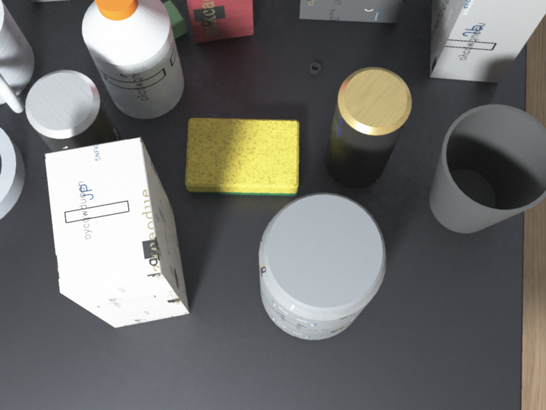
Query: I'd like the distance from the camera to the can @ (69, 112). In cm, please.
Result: 52.2
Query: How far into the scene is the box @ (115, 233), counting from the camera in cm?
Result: 45.9
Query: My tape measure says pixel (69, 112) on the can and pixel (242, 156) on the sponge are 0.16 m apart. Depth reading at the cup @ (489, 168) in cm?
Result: 62.5
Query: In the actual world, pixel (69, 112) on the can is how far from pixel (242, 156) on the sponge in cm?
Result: 16
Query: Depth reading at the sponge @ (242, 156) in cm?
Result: 62.3
